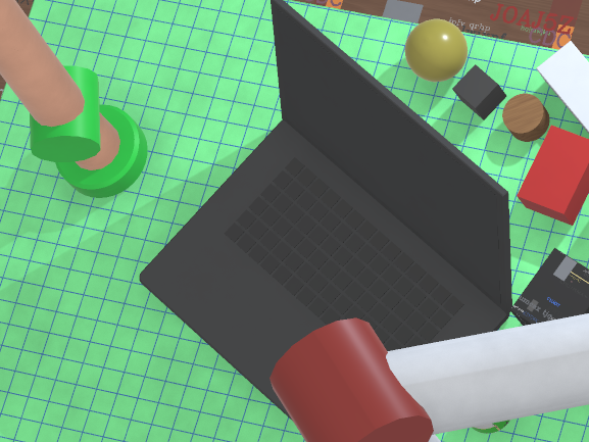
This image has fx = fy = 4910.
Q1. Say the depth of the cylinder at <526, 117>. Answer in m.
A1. Approximately 5.15 m

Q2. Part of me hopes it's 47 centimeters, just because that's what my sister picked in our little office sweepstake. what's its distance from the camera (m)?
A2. Approximately 5.15 m

